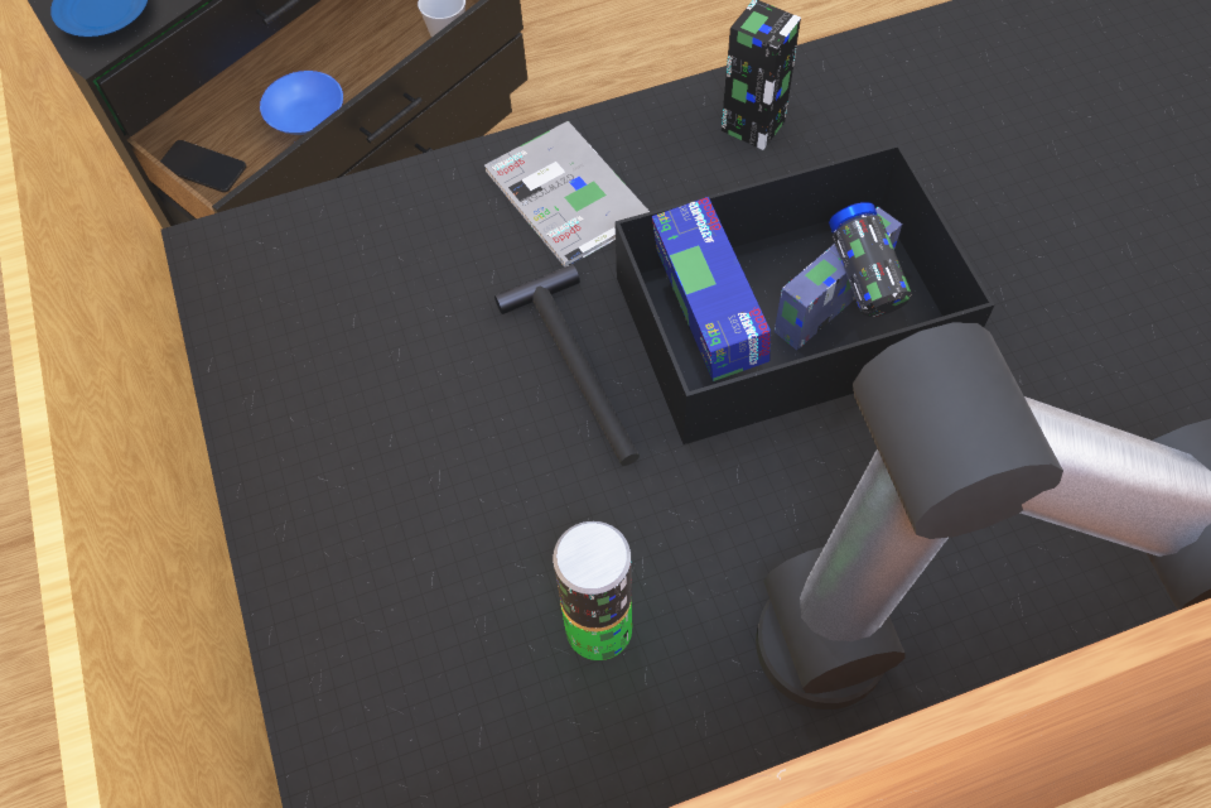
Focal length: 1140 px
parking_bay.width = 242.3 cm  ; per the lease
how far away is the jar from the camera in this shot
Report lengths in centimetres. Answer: 132.6 cm.
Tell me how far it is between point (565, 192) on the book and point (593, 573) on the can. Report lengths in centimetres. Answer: They're about 66.5 cm apart.
